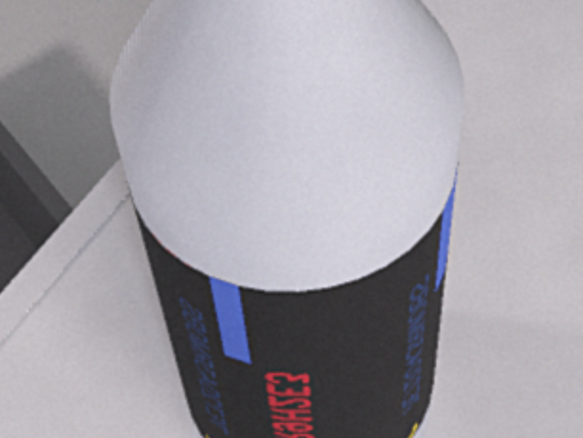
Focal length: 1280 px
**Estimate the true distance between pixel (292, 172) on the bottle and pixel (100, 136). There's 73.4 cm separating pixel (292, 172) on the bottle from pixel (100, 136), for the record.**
73.4 cm.

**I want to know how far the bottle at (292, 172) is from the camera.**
22.1 cm.

